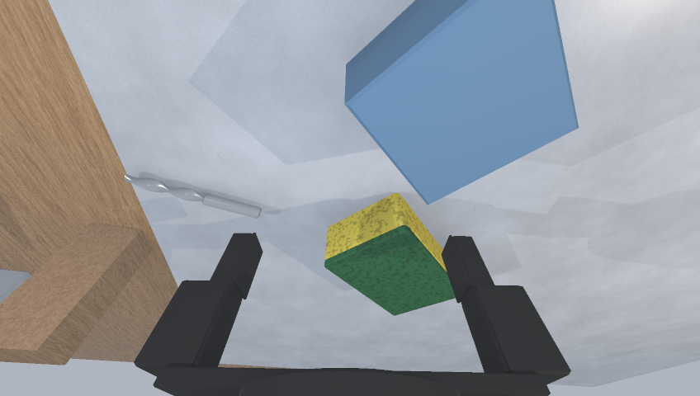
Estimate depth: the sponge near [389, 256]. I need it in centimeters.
That's 17 cm.
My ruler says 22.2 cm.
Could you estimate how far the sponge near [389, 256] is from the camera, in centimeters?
22.2 cm, as you mentioned.
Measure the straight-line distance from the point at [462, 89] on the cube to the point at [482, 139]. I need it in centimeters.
It comes to 2.9 cm.
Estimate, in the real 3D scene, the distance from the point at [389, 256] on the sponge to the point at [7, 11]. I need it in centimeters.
193.5 cm
